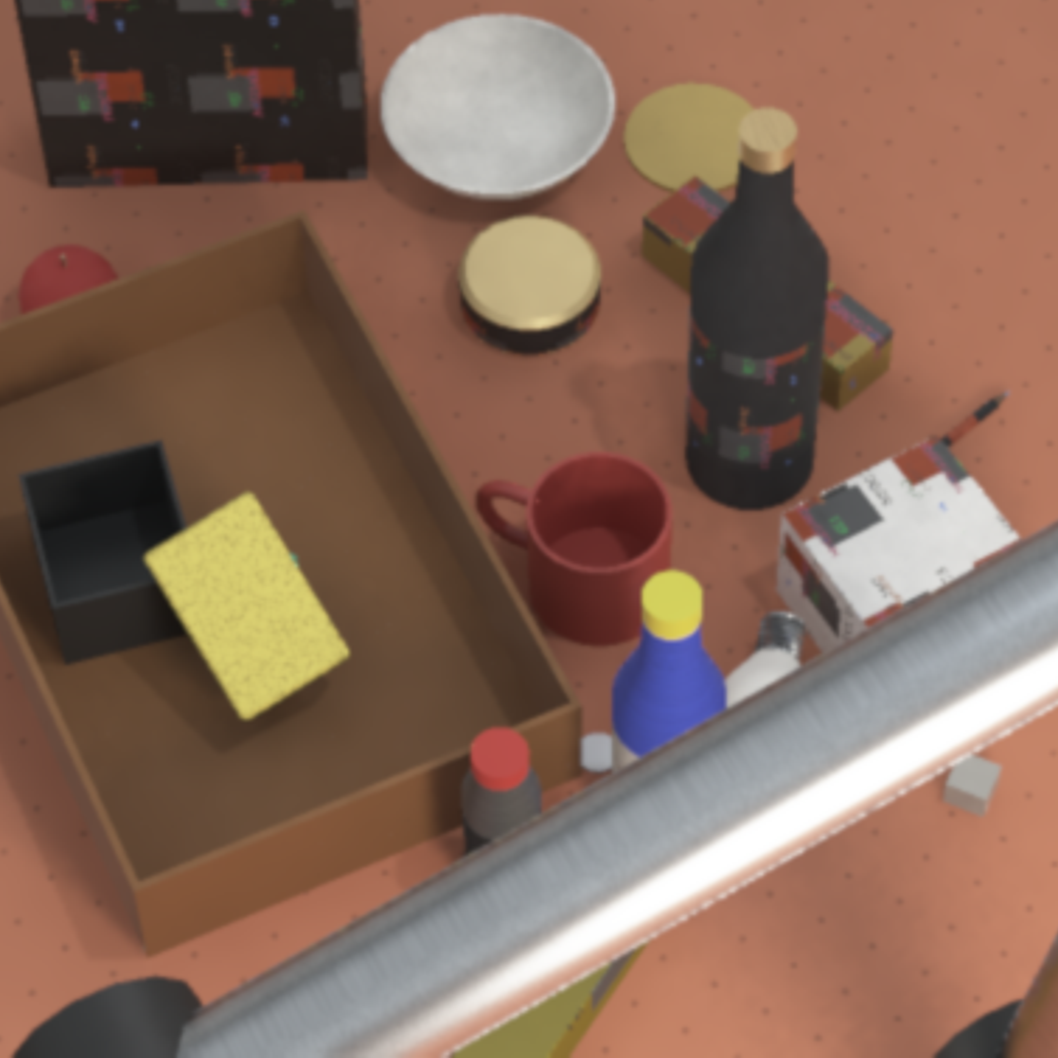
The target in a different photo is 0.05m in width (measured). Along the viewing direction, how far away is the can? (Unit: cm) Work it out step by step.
Real span ~ 8.2 cm
Edge pixels: (461, 286), (599, 286)
Span in the image = 599 - 461 = 138 px
Focal length ~ 3790 px
Distance from the camera = focal length * real span / span in the image = 3790 * 8.2 / 138 = 225.2 cm
